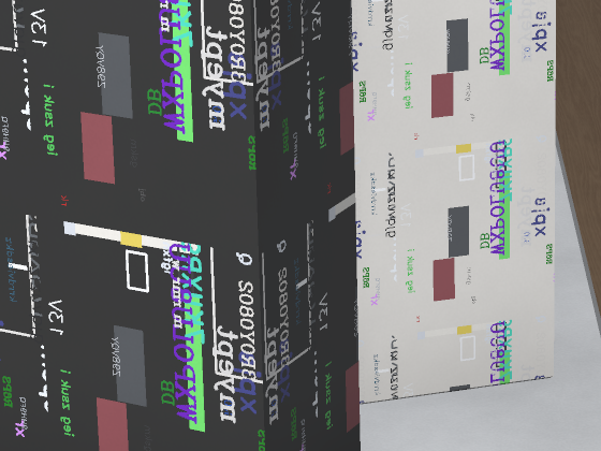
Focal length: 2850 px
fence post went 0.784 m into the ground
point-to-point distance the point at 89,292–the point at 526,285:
0.155 m.
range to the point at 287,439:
0.809 m.
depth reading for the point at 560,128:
4.006 m.
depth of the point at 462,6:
0.857 m.
